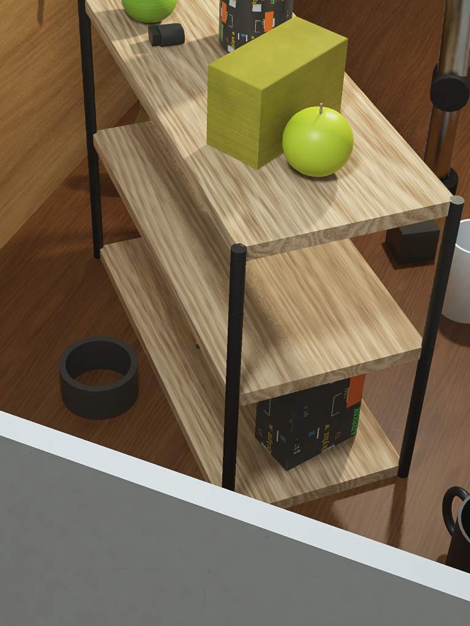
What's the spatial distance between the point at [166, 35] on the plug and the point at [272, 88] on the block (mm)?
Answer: 242 millimetres.
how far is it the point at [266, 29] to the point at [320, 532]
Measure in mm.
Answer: 619 millimetres.
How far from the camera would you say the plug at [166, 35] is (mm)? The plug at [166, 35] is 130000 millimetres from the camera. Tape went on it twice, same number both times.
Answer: It looks closer to 1220 millimetres, so I'd double-check that 130000 millimetres.
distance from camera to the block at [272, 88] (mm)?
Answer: 1023 millimetres.
